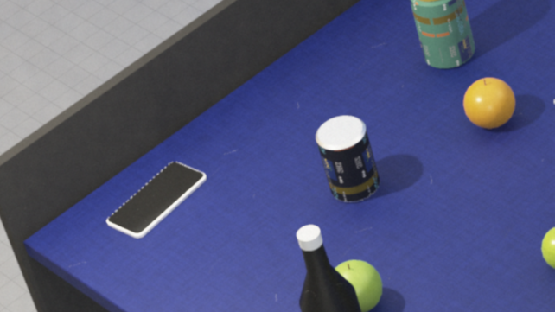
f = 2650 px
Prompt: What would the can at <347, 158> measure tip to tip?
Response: 13 cm

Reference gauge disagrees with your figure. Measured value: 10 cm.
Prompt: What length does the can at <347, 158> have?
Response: 10 cm

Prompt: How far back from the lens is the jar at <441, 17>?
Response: 317 cm

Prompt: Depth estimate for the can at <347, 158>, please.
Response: 304 cm

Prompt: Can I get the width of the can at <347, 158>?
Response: 6 cm

